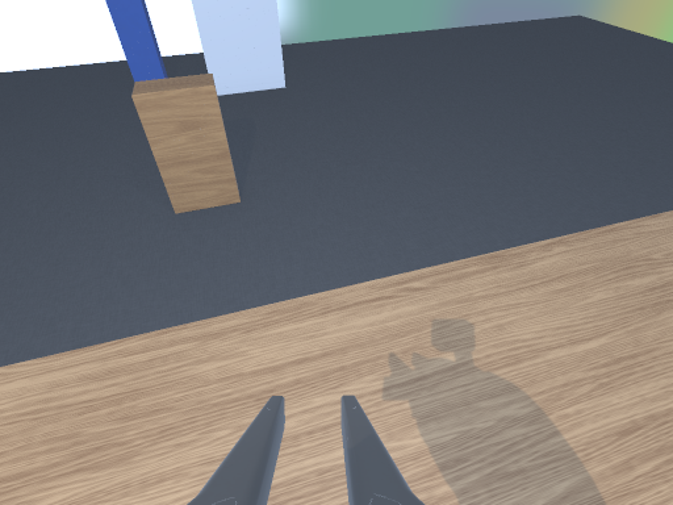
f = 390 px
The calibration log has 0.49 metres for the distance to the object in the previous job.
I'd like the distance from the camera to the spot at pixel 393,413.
0.39 metres
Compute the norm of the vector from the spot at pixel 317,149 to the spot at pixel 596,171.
1.567 metres
